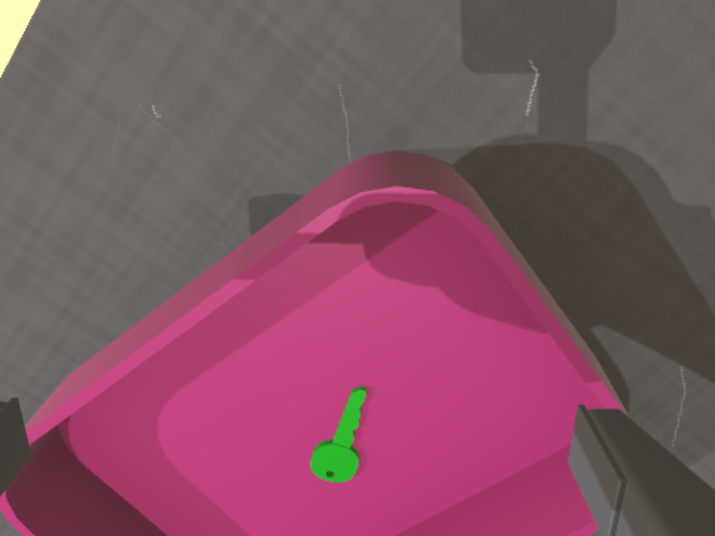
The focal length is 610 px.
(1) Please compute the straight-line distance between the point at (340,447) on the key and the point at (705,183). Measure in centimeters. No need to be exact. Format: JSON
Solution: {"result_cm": 18}
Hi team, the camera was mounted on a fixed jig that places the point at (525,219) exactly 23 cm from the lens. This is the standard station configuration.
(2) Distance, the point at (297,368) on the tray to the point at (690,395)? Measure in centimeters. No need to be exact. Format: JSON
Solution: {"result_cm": 17}
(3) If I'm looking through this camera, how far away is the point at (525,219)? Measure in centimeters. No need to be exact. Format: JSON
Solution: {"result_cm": 23}
